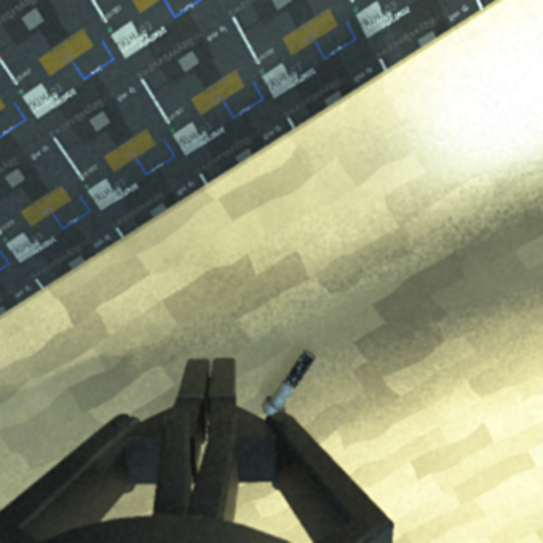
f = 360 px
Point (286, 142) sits 0.175 m from the camera.
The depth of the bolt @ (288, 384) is 0.193 m.
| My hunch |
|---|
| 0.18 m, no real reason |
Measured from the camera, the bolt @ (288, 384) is 0.193 m away.
